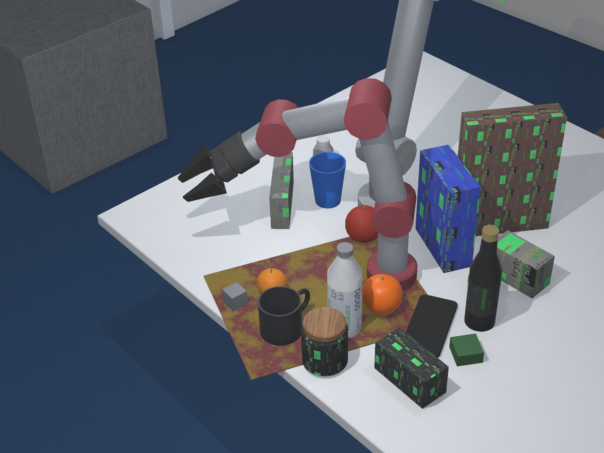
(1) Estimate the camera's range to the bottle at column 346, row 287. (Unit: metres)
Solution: 1.87
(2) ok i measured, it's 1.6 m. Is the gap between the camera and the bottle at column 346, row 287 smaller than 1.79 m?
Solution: yes
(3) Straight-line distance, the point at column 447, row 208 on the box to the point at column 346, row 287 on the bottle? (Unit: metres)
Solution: 0.24
